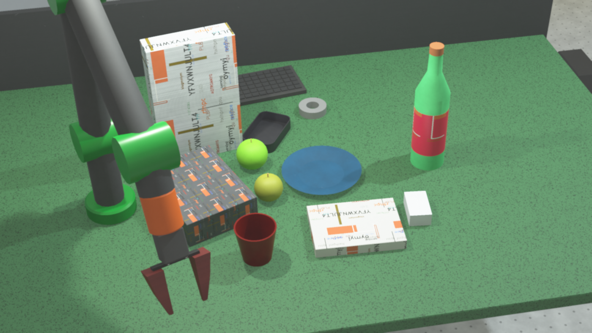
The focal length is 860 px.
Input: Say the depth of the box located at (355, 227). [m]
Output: 1.77 meters
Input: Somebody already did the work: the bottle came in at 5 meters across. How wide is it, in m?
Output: Roughly 0.07 meters. The 5 meters figure must have the wrong number or unit.
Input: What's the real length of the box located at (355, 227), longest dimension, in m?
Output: 0.19 meters
